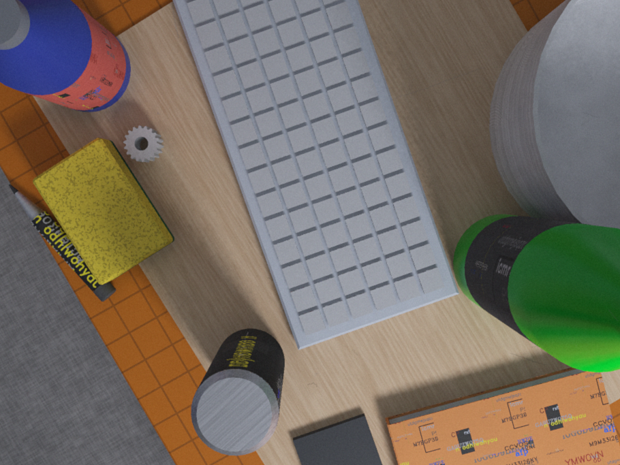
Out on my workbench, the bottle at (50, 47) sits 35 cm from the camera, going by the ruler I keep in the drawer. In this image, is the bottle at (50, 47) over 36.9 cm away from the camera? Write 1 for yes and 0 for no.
0
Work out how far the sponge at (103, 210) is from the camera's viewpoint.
44.2 cm
